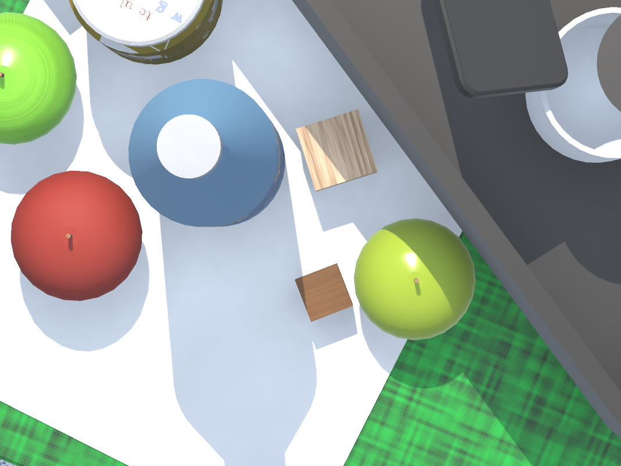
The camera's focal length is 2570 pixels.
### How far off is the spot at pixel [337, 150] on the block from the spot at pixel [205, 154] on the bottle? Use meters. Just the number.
0.27

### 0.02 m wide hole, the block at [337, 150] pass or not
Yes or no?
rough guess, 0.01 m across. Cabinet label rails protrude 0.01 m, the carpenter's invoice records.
No.

